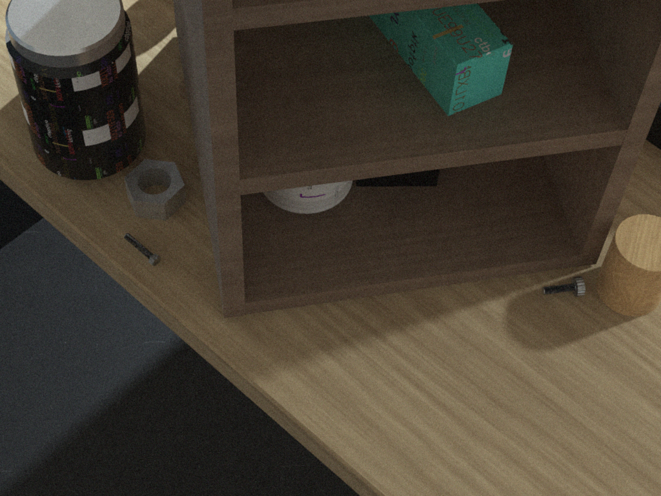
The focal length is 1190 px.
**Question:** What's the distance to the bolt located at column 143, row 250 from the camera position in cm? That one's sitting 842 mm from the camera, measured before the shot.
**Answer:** 84.2 cm

